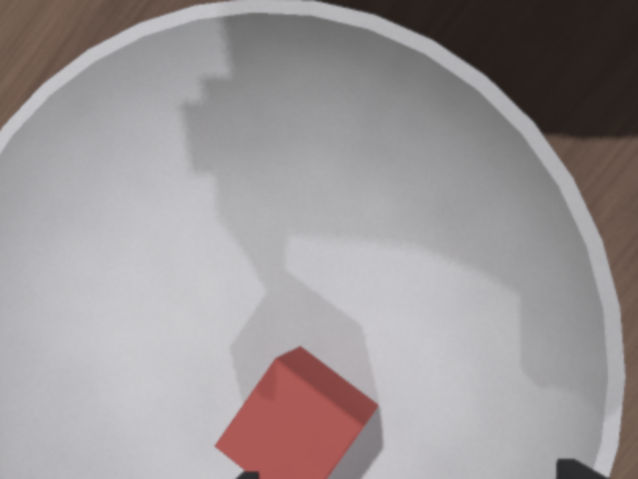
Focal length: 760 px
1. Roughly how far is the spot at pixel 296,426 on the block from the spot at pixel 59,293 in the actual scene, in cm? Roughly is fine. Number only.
7
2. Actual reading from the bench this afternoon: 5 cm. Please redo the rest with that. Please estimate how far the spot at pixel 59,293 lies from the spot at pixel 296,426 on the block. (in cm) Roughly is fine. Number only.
5
